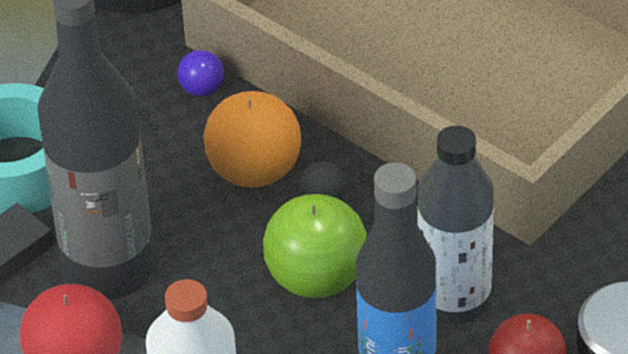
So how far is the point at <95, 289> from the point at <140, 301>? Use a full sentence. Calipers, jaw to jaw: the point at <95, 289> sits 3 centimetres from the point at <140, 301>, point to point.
The Euclidean distance from the point at <95, 289> to the point at <140, 301> measures 3 centimetres.

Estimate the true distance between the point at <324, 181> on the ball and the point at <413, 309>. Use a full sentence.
A straight line from the point at <324, 181> on the ball to the point at <413, 309> would be 18 centimetres long.

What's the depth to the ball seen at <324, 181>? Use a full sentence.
The ball seen at <324, 181> sits 171 centimetres from the camera.

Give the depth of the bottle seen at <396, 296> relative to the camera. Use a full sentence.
The z-distance from the camera to the bottle seen at <396, 296> is 154 centimetres.

